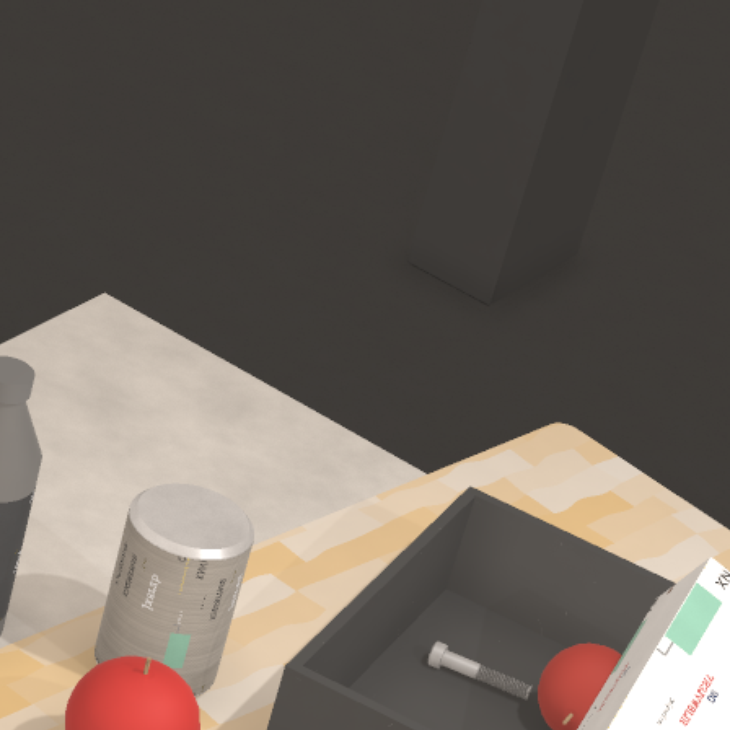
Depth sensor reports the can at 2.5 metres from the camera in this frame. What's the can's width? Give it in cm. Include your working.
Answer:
Depth ≈ 250.0 cm (given)
Opposite edges: (114, 568), (235, 601)
Size in the image = √((235 − 114)² + (601 − 568)²) = 125 px
Focal length ≈ 3390 px
Real size = depth × size in the image ÷ focal length = 250.0 × 125 ÷ 3390 = 9.2 cm
